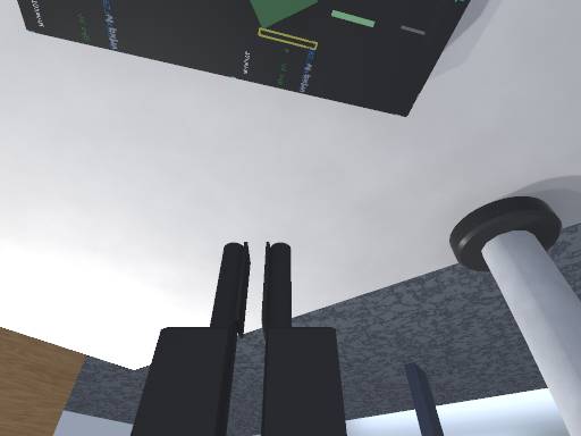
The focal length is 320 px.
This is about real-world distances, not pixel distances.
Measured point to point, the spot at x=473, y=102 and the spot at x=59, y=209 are 34.3 centimeters apart.
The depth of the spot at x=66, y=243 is 31.7 centimeters.
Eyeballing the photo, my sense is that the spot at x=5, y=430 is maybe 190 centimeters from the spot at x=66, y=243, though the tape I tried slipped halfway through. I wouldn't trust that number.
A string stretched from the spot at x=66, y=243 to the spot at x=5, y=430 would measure 207.6 centimeters.
